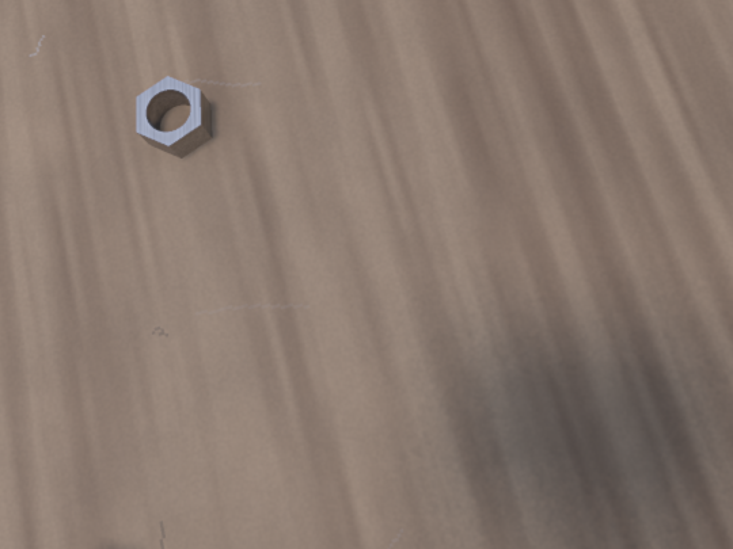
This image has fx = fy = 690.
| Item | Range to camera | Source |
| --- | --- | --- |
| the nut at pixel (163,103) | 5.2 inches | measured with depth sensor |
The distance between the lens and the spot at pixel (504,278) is 4.7 inches.
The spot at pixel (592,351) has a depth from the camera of 4.6 inches.
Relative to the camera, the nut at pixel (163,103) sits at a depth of 5.2 inches.
